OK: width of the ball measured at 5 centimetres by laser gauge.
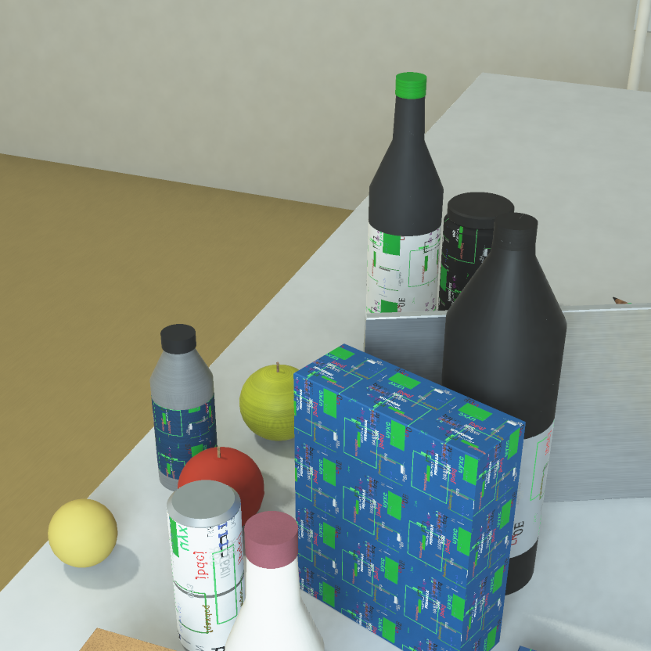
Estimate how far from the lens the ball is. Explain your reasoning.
Real span: about 5.0 cm (given)
Edges: (58, 557), (107, 509)
Apparent span = sqrt((107 - 58)^2 + (557 - 509)^2) = 69 px
Focal length: about 1130 px
Depth = focal length * real span / apparent span = 1130 * 5.0 / 69 = 81.9 cm
